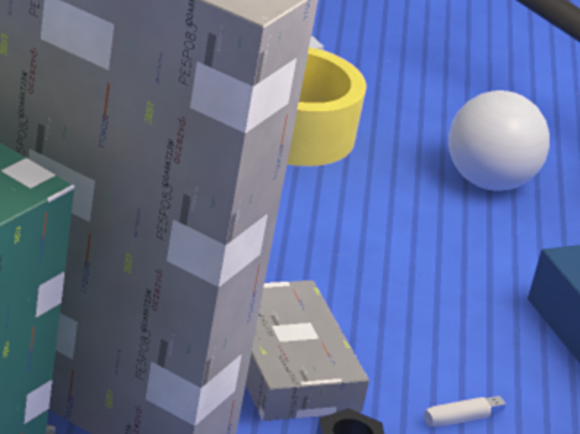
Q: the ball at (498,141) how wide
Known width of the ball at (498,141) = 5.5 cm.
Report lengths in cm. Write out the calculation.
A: True span ≈ 5.5 cm (from the question)
So the width is 5.5 cm.
